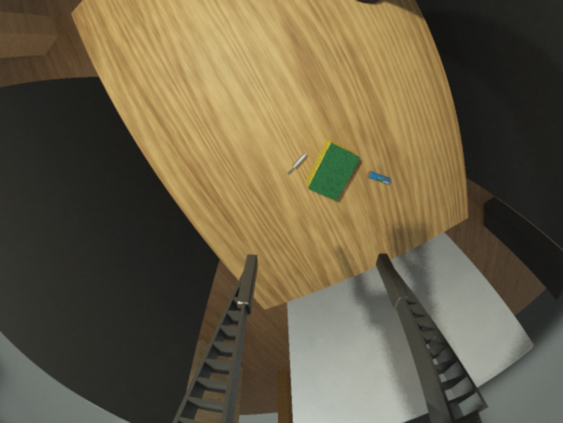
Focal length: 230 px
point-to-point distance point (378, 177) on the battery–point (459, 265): 464 mm
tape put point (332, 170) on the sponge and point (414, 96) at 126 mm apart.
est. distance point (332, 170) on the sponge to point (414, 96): 126 mm
